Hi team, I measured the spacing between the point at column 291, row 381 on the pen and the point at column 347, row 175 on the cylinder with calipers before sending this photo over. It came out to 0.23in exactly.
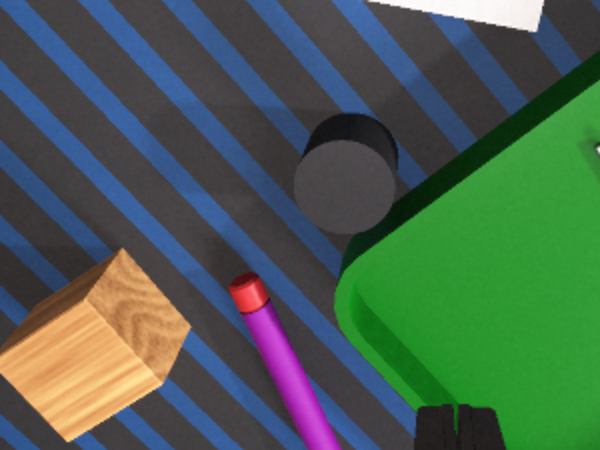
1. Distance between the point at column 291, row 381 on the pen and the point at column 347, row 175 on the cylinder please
I think there's been a mix-up: it looks like 3.2in, not 0.23in.
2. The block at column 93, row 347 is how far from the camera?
around 10.4in
